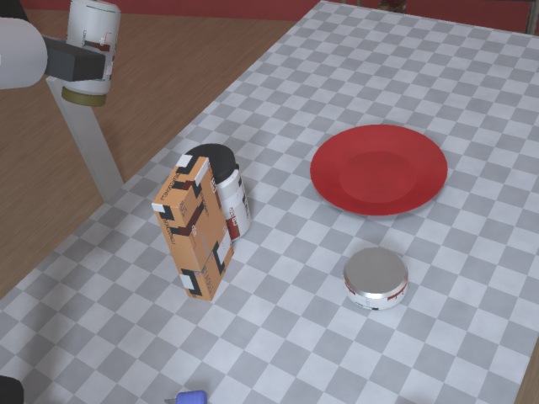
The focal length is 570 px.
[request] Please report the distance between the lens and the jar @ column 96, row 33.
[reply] roughly 69.8 cm
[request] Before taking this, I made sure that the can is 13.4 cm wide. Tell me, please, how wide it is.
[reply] 13.4 cm
